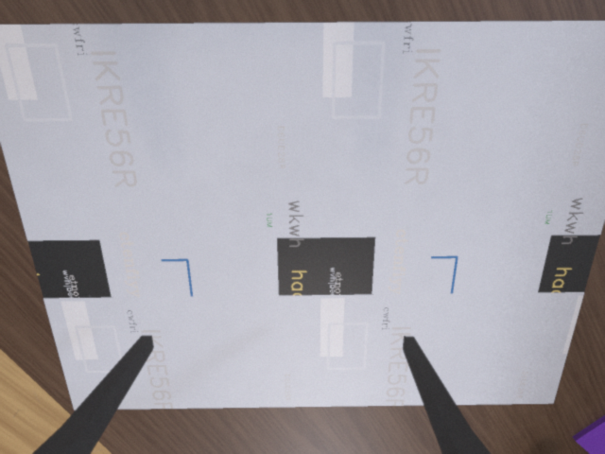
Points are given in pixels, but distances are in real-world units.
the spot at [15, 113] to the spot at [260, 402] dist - 20 centimeters
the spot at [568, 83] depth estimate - 16.1 centimeters
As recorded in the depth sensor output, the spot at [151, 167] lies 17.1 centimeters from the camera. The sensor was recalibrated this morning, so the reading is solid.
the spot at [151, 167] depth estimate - 17.1 centimeters
